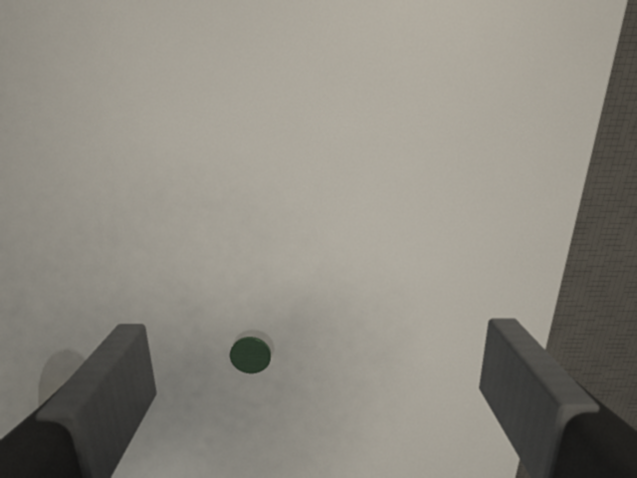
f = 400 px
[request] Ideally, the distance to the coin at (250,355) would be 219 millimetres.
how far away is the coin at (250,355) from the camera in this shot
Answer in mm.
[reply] 183
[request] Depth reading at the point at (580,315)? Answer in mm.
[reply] 950
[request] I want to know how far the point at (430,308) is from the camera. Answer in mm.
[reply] 178
